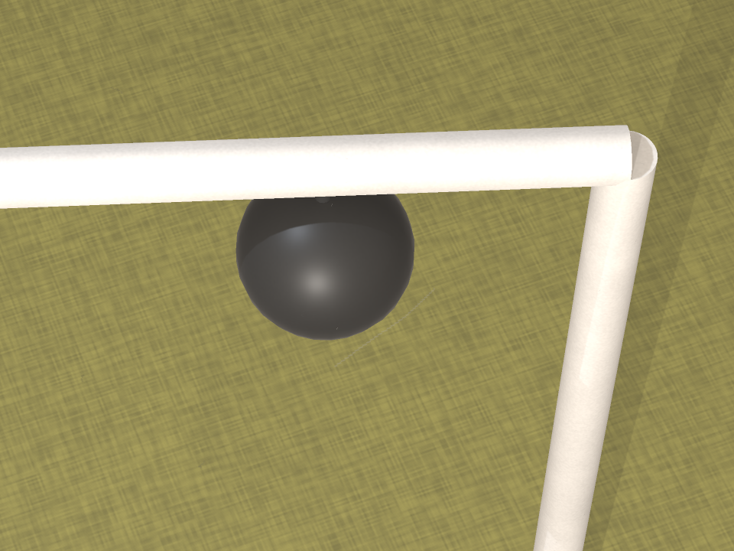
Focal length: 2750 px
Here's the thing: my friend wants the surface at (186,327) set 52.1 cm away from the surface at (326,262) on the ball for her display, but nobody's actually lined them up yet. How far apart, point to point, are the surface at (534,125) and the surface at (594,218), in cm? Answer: about 47 centimetres
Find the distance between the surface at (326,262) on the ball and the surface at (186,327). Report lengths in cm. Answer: about 42.7 centimetres
